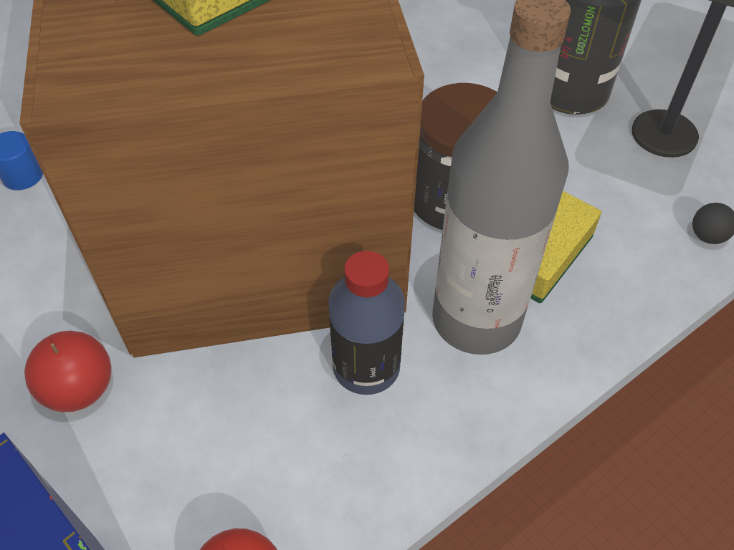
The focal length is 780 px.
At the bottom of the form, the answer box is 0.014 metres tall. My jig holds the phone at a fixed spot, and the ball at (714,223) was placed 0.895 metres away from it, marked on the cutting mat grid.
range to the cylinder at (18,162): 0.944 metres
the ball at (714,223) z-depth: 0.895 metres
